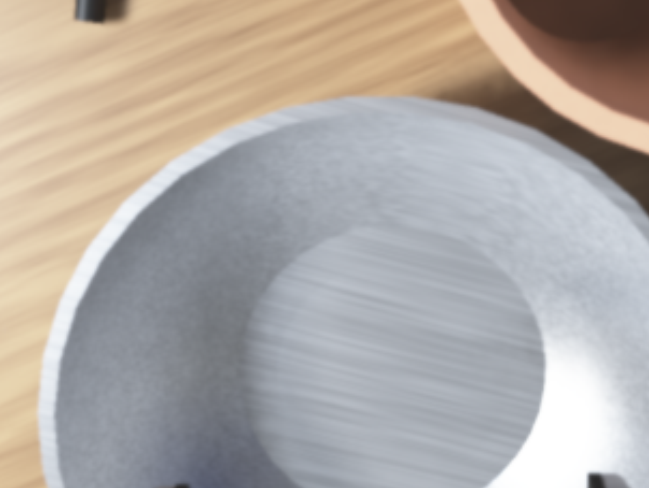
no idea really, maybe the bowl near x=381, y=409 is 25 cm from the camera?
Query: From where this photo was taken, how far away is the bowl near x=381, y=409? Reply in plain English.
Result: Seen from the camera, the bowl near x=381, y=409 lies at a depth of 20.9 cm.
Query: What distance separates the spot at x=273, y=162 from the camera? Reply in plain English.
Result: The spot at x=273, y=162 has a depth from the camera of 17.9 cm.
